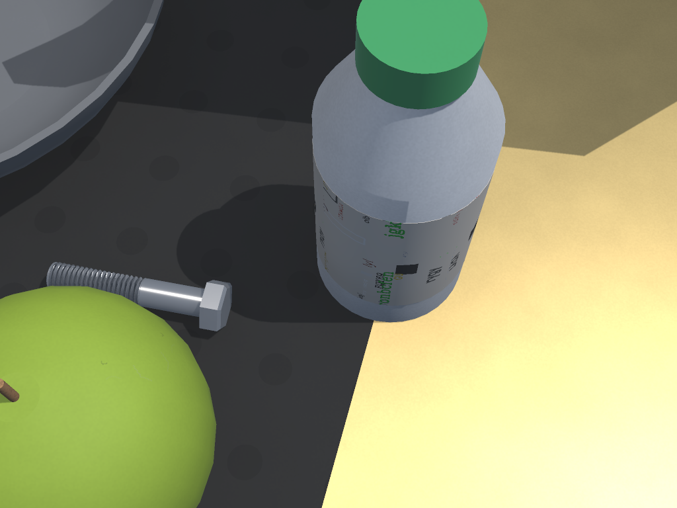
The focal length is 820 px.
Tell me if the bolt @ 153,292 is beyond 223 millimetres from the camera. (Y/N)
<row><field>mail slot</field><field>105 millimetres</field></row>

Y

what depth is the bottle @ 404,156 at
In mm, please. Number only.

202

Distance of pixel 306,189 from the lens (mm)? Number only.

307

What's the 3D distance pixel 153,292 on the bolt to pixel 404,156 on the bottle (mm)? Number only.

113

